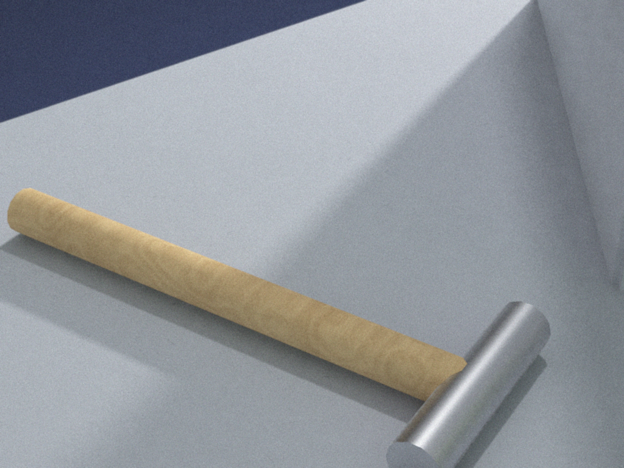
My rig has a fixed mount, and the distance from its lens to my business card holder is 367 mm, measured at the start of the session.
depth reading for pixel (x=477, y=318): 624 mm
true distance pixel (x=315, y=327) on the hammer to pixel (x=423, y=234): 122 mm
